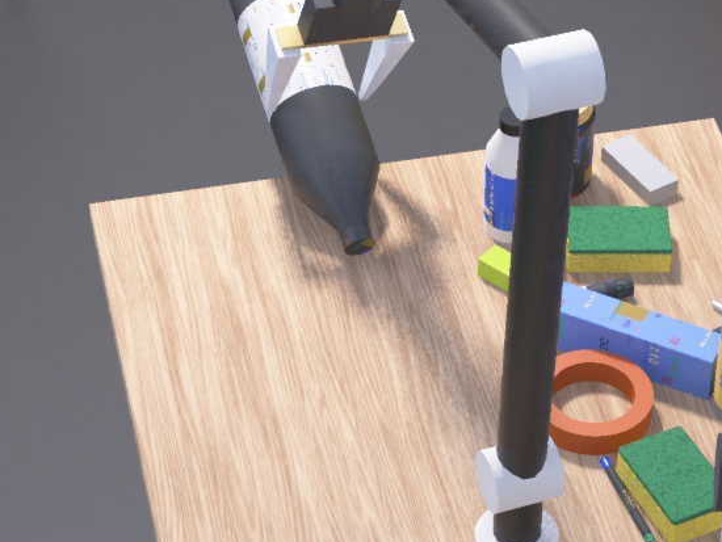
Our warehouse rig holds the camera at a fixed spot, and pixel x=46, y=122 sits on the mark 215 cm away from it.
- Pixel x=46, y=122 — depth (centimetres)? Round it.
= 215
